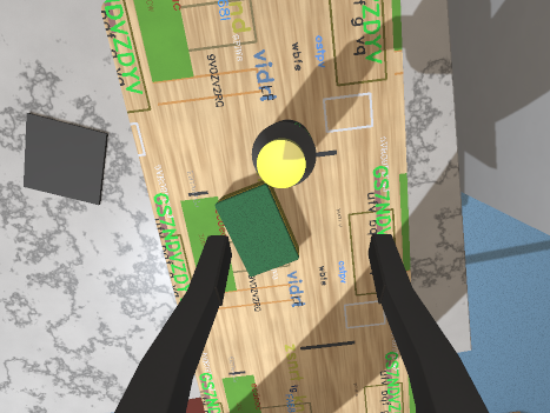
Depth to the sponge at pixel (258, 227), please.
~32.2 centimetres
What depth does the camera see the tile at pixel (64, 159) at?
~34.6 centimetres
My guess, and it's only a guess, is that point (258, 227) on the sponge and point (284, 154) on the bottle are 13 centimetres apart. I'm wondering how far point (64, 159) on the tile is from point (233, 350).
~28.2 centimetres
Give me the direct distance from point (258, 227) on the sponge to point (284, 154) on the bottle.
~13.8 centimetres
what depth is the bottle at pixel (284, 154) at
~19.6 centimetres
